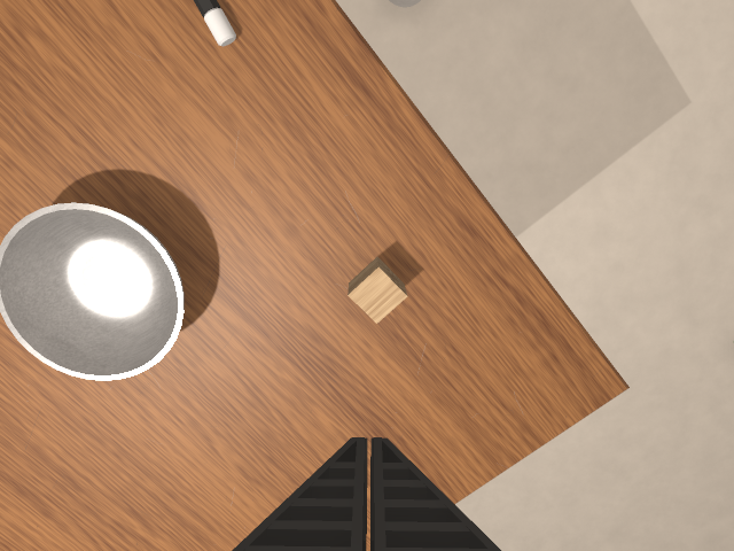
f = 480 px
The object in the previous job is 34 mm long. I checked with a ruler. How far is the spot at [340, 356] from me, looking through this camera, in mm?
281 mm.
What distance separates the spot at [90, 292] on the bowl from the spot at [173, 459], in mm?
117 mm.
